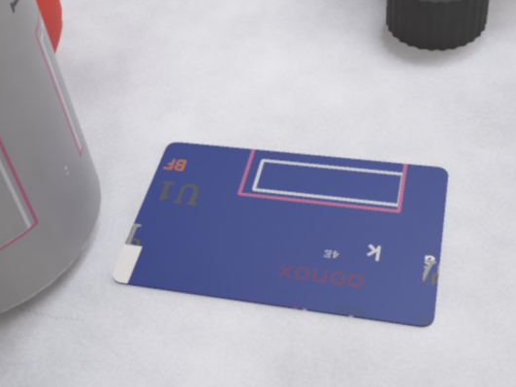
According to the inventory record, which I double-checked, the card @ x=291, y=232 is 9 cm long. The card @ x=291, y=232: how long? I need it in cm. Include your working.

True size ≈ 9.0 cm (as stated)
There's nothing to calculate: the length is 9.0 cm.
